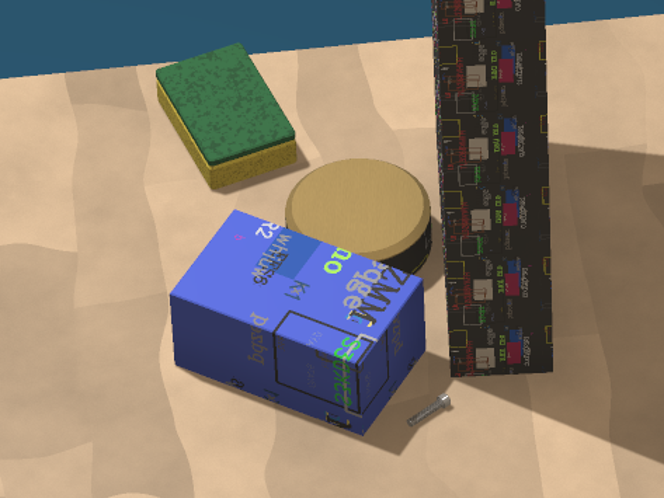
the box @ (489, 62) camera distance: 13 feet.
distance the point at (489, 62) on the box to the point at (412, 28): 4 feet.
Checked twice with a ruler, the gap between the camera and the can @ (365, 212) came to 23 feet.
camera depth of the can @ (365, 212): 23 feet.
